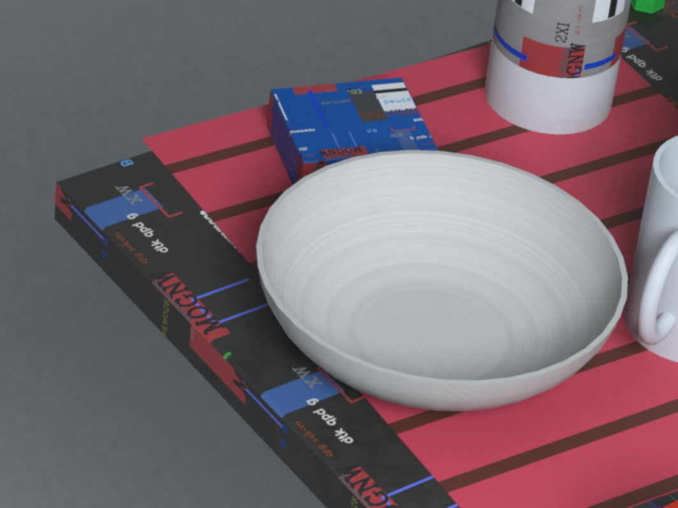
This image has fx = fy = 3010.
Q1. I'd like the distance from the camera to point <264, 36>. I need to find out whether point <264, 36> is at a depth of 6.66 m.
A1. Maybe 3.36 m.

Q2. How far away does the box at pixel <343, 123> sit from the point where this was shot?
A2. I'd say 1.69 m.

